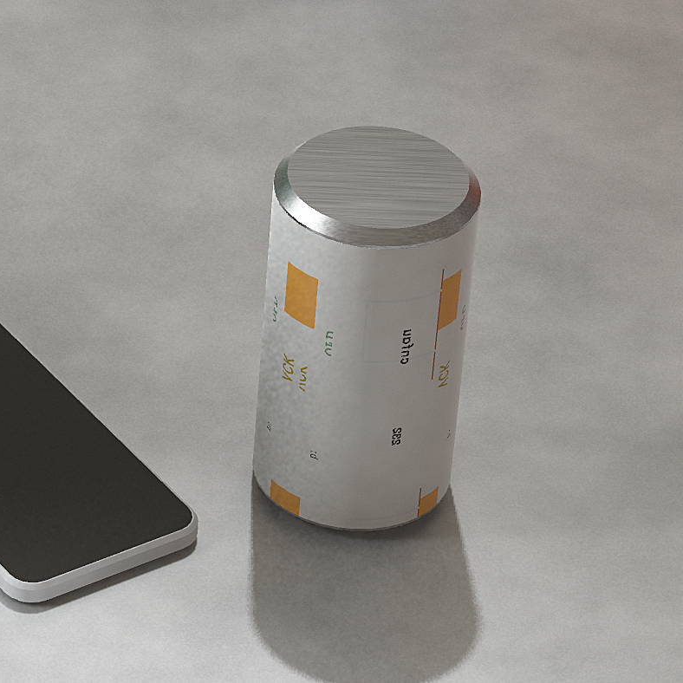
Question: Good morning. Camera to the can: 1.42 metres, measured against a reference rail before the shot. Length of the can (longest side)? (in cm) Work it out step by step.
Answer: Distance from the camera: about 142.0 cm (your figure)
Opposite edges: (346, 531), (382, 127)
Apparent size = sqrt((382 - 346)^2 + (531 - 127)^2) = 406 px
Focal length: about 4360 px
Real size = distance from the camera * apparent size / focal length = 142.0 * 406 / 4360 = 13.2 cm
